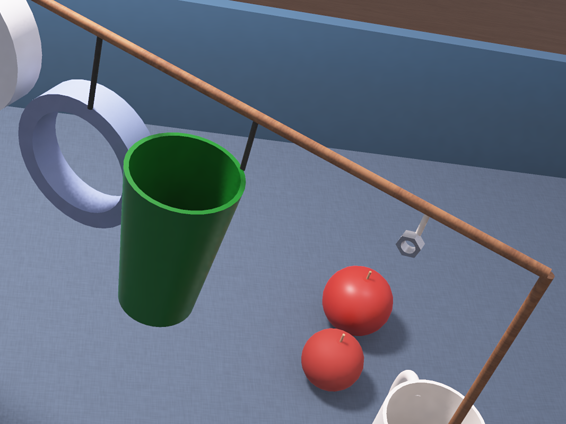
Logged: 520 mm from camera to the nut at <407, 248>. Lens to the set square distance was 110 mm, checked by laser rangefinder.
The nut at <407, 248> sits 520 mm from the camera.
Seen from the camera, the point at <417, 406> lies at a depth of 816 mm.
